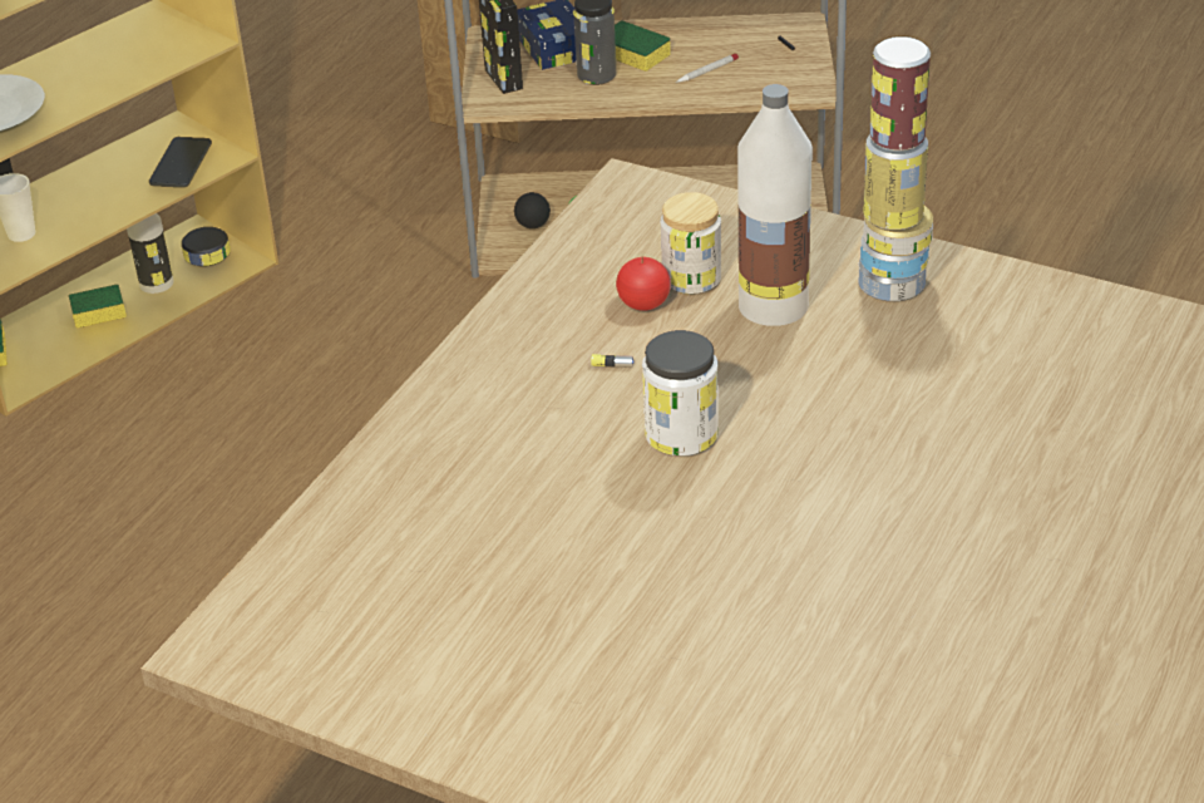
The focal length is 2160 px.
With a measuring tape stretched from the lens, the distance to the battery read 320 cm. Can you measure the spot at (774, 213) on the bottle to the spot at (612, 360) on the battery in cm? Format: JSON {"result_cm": 32}
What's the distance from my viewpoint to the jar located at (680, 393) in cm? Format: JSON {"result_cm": 297}
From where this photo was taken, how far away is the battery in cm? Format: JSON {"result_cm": 320}
